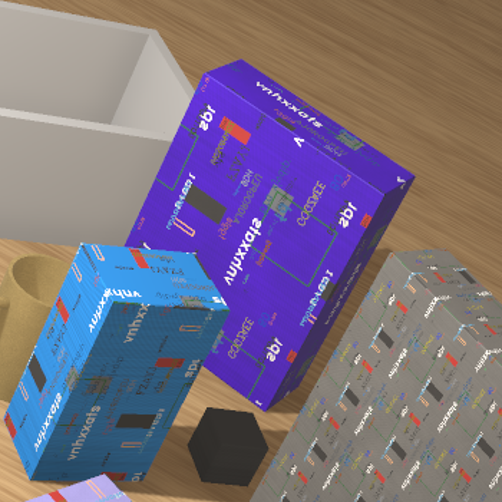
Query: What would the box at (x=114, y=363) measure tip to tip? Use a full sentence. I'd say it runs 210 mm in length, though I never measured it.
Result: Along its longest axis, the box at (x=114, y=363) measures 180 mm.
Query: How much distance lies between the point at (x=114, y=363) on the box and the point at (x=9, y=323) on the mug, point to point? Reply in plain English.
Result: Straight-line distance, the point at (x=114, y=363) on the box to the point at (x=9, y=323) on the mug: 113 mm.
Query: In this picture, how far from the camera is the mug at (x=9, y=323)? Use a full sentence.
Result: Relative to the camera, the mug at (x=9, y=323) sits at a depth of 1226 mm.
